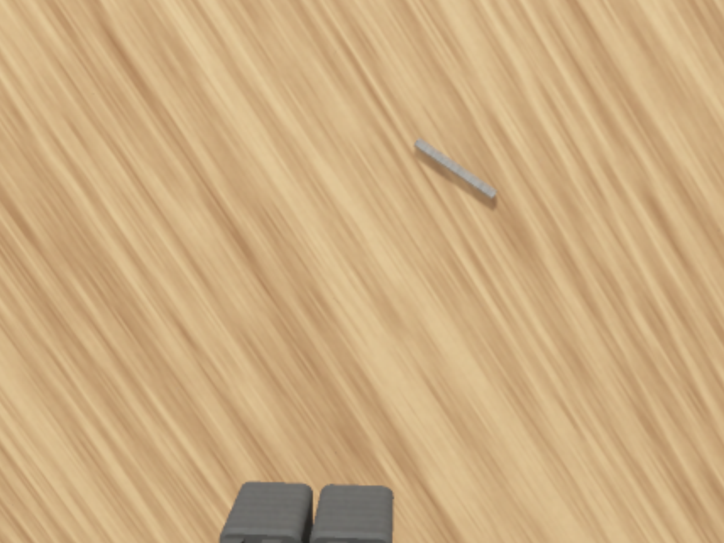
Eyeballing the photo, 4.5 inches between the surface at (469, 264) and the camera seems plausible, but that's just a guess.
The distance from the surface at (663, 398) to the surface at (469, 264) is 4 inches.
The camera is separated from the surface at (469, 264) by 15.6 inches.
